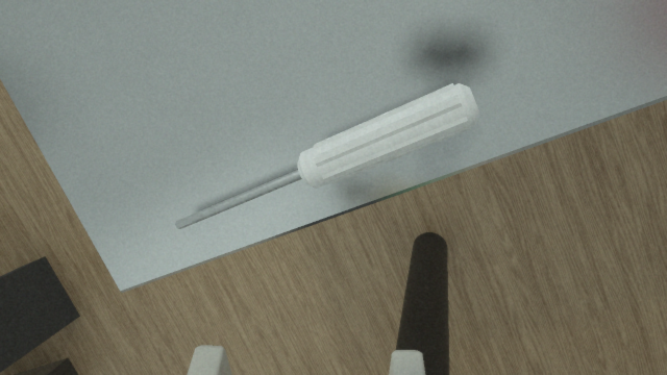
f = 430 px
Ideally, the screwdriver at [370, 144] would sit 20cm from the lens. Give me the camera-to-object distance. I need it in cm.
About 17.2cm
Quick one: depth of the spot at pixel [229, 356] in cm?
About 142cm
